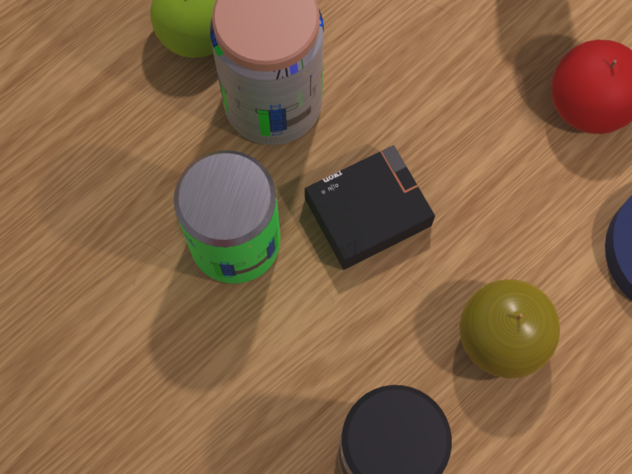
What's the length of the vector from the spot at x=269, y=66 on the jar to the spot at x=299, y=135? 13.4 cm
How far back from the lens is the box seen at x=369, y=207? 81.6 cm
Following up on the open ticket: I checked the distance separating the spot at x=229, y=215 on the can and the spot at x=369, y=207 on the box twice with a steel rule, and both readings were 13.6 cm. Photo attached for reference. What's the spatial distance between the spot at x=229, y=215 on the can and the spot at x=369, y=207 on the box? 13.6 cm
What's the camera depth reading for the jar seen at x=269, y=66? 71.9 cm
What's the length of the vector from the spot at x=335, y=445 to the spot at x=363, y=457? 11.2 cm
